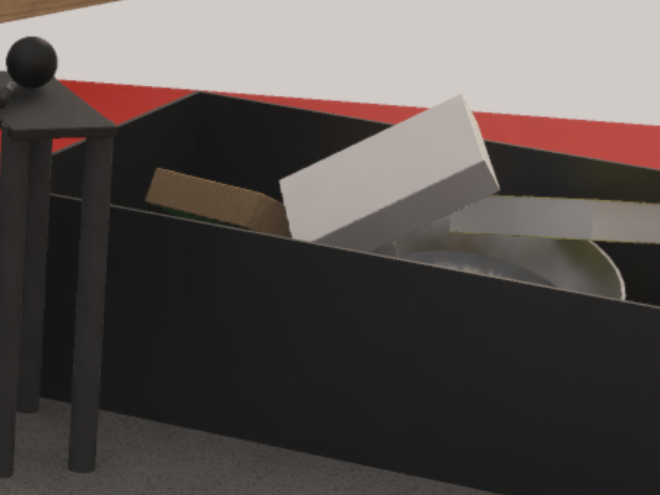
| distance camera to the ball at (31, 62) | 280 cm |
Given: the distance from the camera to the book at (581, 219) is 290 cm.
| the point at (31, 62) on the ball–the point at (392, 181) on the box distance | 32 cm |
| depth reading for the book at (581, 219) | 290 cm |
